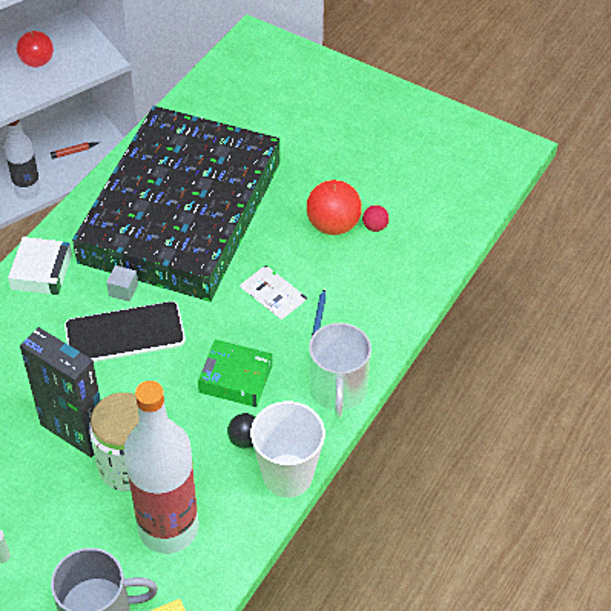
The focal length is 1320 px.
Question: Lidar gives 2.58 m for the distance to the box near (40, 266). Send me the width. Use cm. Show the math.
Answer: Distance from the camera ~ 258.0 cm (given)
Endpoints: (14, 262), (66, 269)
Size in the image = sqrt((66 - 14)**2 + (269 - 262)**2) = 52 px
Physical size = distance from the camera * size in the image / focal length = 258.0 * 52 / 1320 = 10.2 cm
